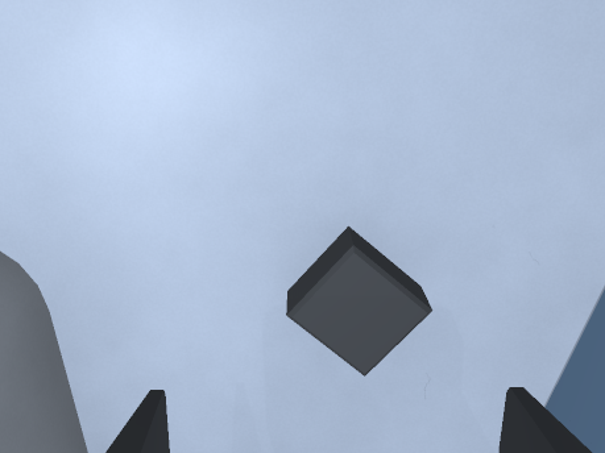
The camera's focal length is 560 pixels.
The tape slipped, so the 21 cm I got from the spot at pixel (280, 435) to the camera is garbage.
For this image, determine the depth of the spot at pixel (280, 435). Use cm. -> 19.9
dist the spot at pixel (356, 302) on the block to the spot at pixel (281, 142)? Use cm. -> 5.1
